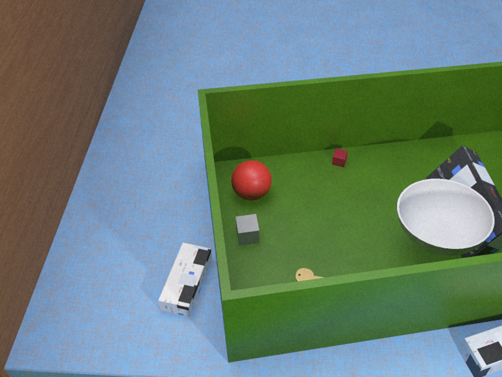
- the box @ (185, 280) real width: 52 mm
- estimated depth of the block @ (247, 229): 965 mm
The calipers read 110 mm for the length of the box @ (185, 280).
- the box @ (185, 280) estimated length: 110 mm
